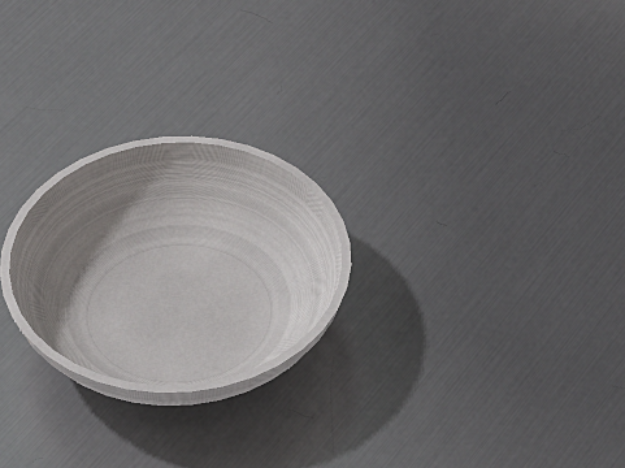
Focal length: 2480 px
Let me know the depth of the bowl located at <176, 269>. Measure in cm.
82.9
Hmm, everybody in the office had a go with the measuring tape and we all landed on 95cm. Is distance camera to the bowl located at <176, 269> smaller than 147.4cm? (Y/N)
Y
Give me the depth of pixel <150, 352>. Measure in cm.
92.1
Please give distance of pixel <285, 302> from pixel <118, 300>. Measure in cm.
6.3
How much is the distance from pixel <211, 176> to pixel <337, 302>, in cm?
9.2
